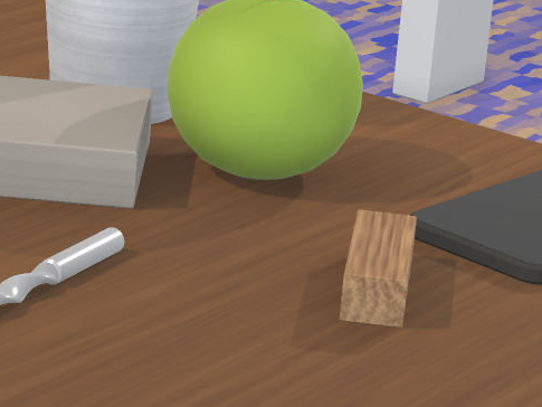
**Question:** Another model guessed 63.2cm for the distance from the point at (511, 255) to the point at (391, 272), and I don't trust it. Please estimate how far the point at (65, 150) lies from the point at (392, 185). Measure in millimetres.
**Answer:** roughly 150 millimeters

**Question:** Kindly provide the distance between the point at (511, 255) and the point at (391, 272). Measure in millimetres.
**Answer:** roughly 76 millimeters

